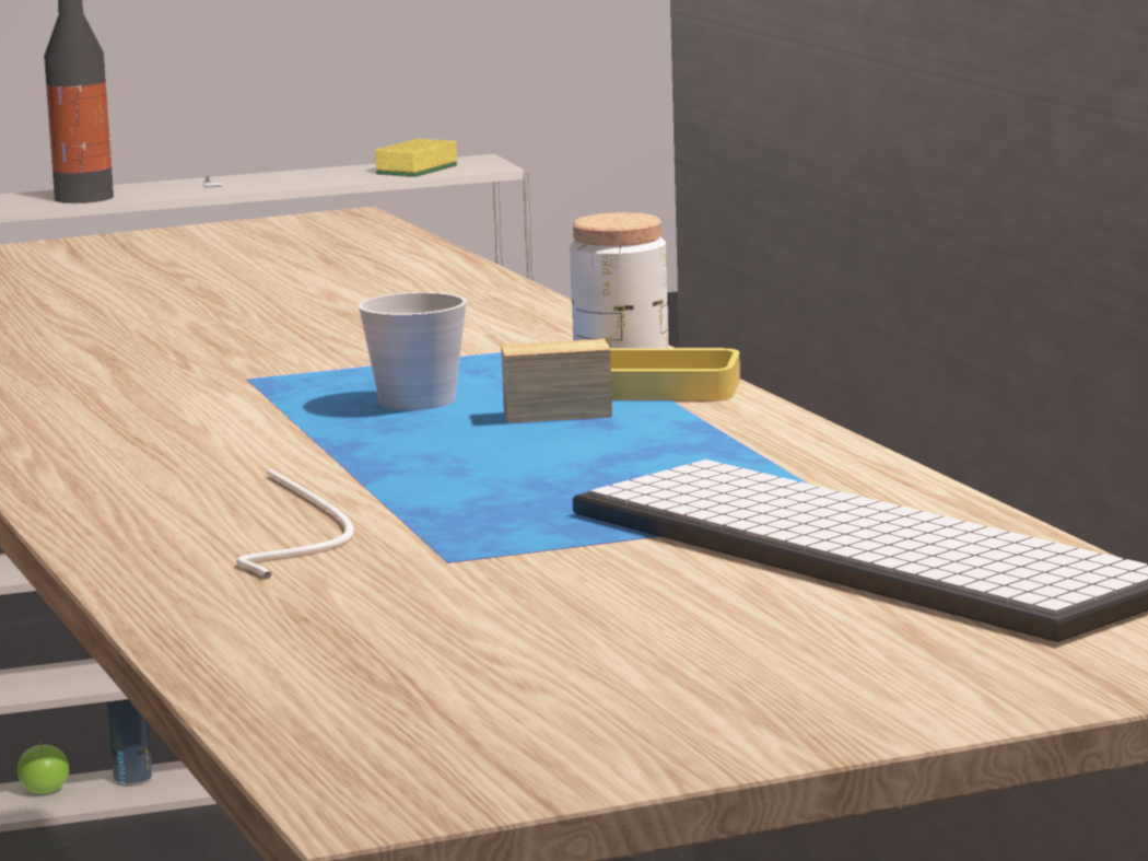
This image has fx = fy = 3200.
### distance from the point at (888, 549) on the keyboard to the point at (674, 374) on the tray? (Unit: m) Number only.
0.51

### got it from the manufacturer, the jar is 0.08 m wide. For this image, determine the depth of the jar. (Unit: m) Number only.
2.68

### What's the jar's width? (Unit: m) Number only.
0.08

